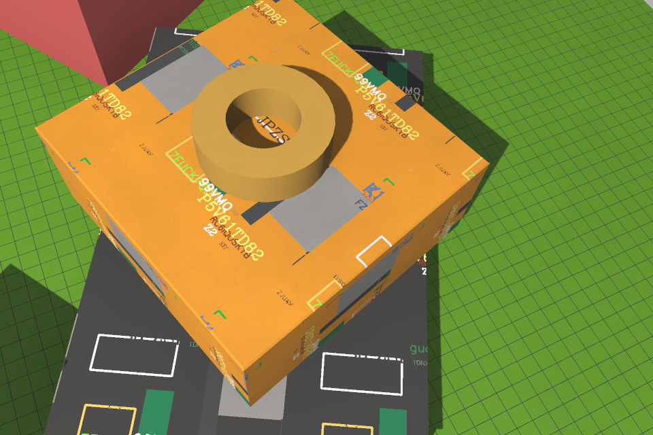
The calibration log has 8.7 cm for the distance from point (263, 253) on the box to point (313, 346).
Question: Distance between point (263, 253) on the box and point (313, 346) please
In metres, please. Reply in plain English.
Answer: I'll go with the given 0.087 m.

